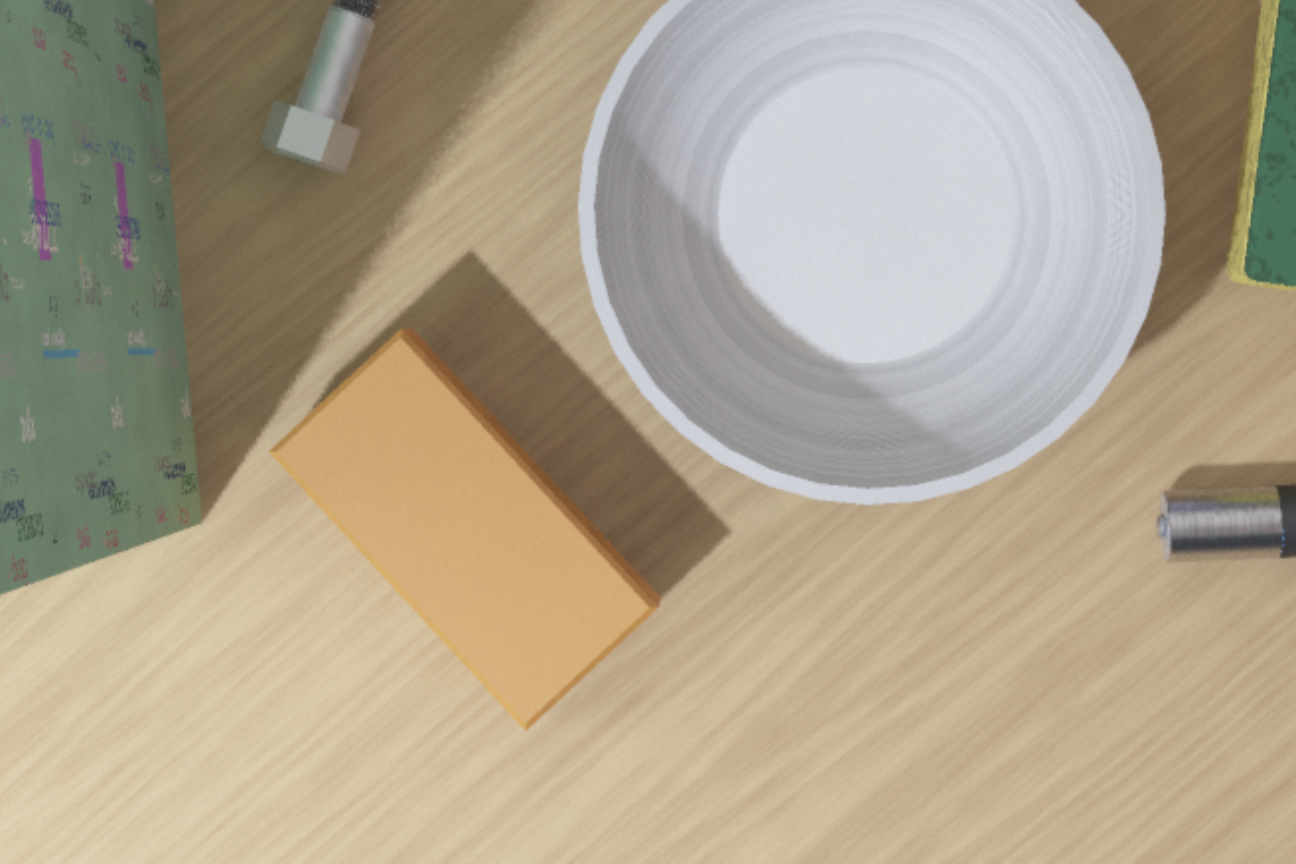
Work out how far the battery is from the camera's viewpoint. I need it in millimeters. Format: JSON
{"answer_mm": 723}
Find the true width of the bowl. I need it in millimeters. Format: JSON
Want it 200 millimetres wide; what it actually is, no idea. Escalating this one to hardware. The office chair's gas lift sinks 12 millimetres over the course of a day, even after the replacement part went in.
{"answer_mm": 111}
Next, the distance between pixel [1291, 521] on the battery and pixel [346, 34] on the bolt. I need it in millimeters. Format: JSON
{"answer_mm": 208}
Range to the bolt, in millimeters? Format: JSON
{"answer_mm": 728}
